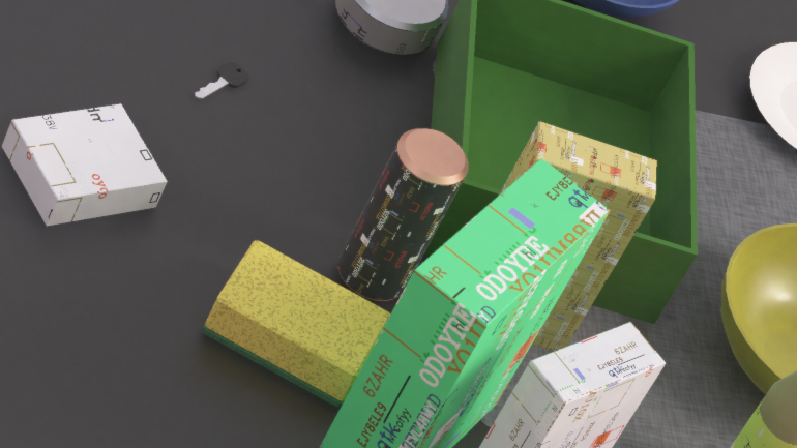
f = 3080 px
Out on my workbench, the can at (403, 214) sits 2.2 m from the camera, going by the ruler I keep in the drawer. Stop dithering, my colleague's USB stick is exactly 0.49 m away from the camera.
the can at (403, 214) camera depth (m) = 2.2
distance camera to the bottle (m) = 2.19
